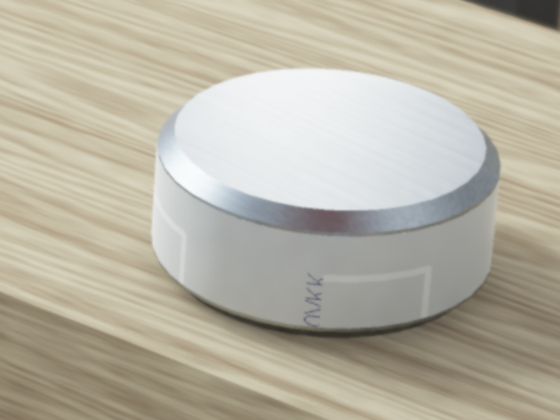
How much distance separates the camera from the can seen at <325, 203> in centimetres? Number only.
93.8

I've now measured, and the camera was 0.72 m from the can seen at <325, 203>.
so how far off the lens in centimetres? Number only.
72

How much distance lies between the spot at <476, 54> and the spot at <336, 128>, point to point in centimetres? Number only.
10.3

